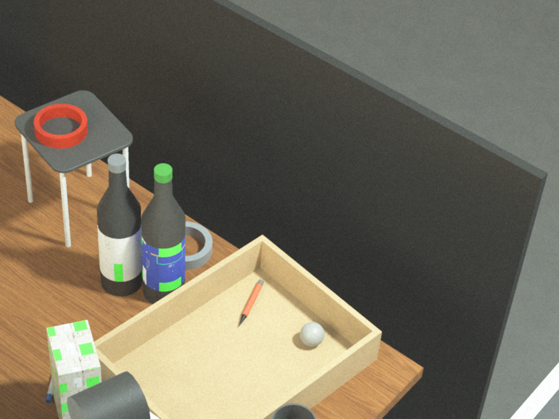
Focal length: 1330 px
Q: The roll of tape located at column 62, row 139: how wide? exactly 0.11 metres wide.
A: 0.11 metres
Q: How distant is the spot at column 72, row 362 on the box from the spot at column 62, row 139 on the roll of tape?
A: roughly 0.55 metres
